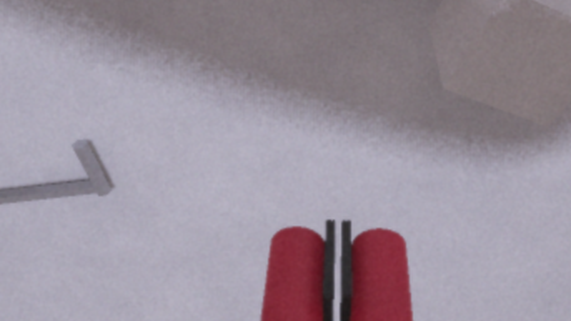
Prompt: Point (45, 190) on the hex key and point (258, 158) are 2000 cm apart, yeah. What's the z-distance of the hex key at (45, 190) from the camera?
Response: It's roughly 34.1 cm from the lens.

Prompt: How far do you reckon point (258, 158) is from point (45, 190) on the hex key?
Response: That 2000 cm doesn't fit this picture. I'd estimate 11.5 cm.

